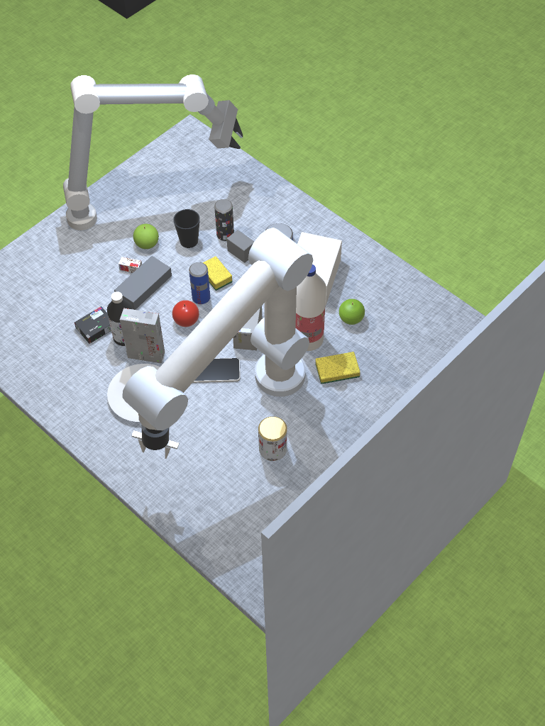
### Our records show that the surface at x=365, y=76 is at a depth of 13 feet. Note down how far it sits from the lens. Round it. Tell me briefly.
It's 13 feet away.

